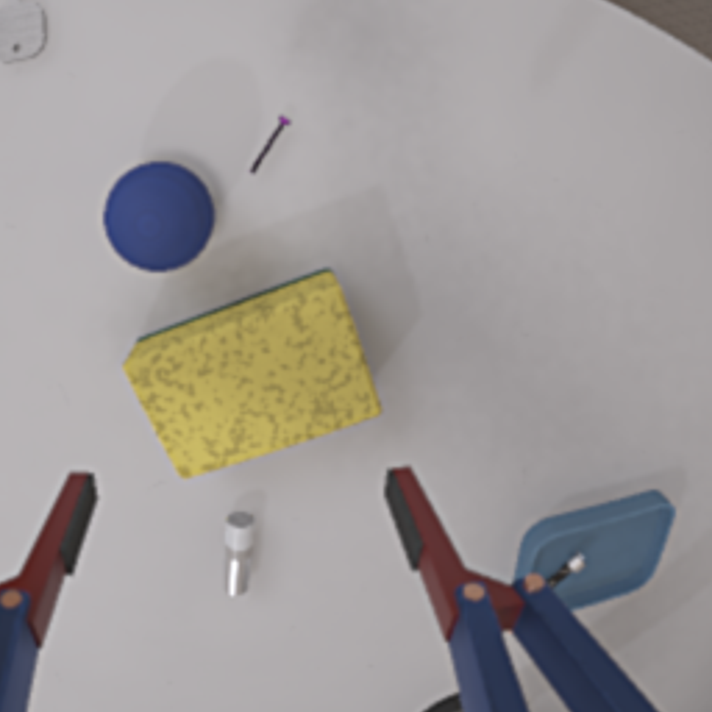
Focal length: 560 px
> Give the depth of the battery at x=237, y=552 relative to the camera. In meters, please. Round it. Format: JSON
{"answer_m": 0.27}
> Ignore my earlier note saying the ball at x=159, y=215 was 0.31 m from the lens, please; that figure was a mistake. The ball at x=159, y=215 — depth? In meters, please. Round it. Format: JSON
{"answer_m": 0.18}
